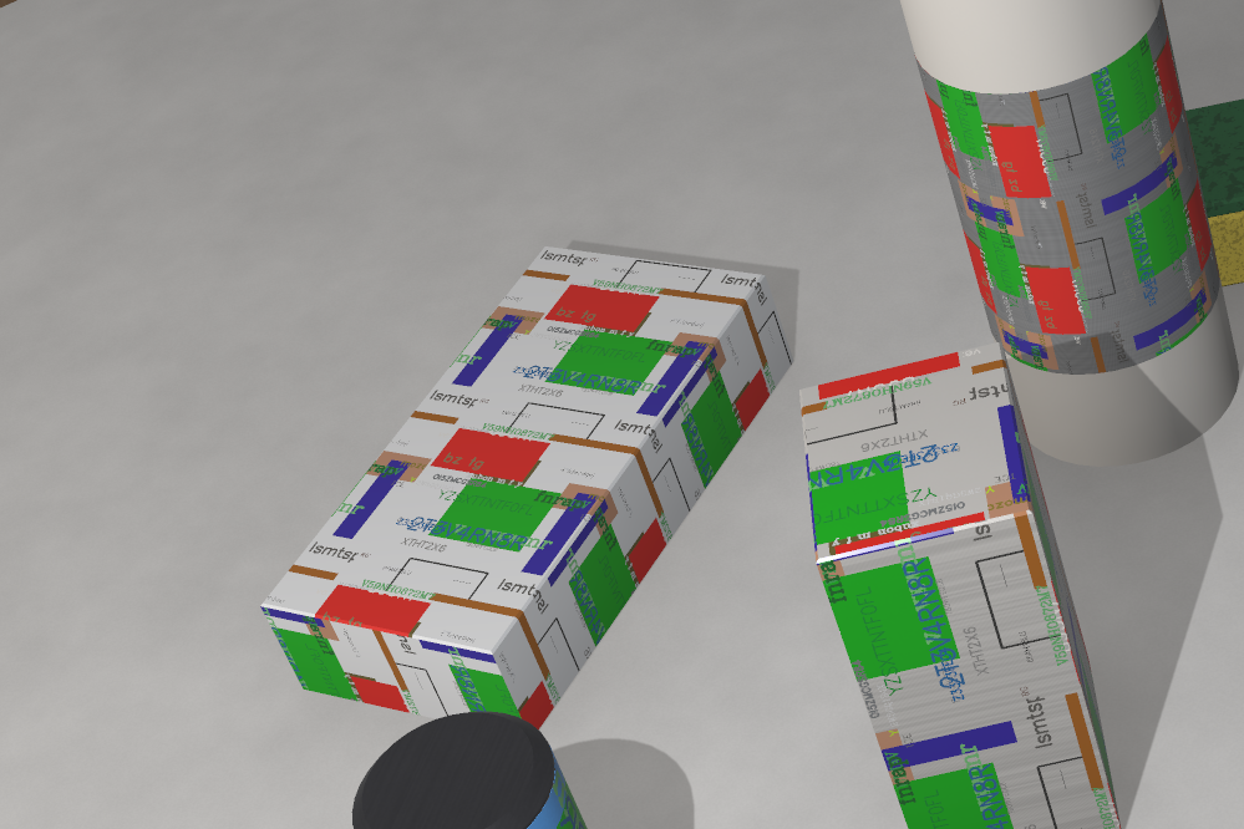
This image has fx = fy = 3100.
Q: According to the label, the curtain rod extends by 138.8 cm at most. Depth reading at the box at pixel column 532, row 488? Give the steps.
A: True size ≈ 19.1 cm
Edge pixels: (370, 704), (714, 269)
Size in pixels = √((714 − 370)² + (704 − 269)²) = 555 px
Depth = focal length × true size / size in pixels = 3100 × 19.1 / 555 = 106.7 cm
